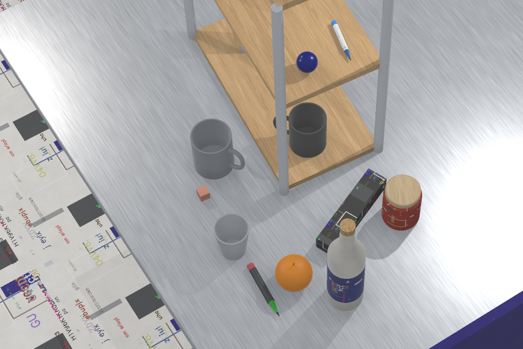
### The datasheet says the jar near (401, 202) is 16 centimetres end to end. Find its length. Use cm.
16 centimetres

